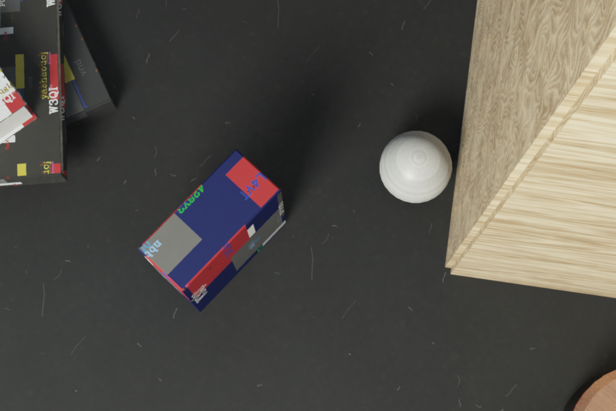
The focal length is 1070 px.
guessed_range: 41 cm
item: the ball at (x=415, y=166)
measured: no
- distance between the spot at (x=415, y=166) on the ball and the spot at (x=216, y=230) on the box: 12 cm.
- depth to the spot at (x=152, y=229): 61 cm.
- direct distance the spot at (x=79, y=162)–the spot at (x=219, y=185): 13 cm.
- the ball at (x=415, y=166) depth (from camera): 57 cm.
